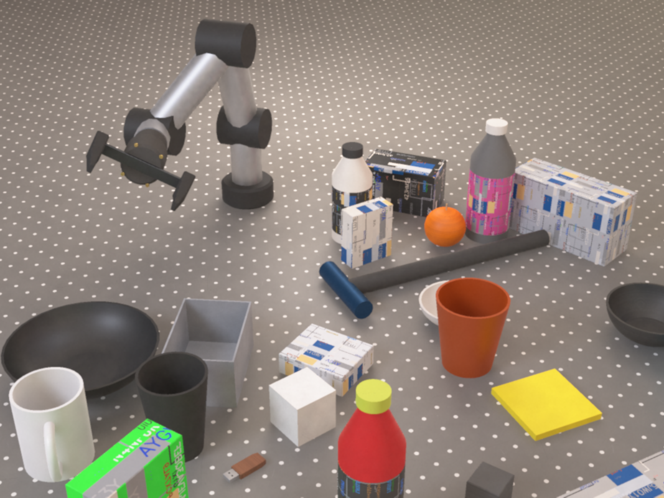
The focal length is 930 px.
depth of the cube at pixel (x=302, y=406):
982 mm
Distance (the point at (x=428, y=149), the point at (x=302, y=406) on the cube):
794 mm
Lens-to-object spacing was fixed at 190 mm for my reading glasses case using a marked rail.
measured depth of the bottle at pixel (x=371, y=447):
788 mm
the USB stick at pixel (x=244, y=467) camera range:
966 mm
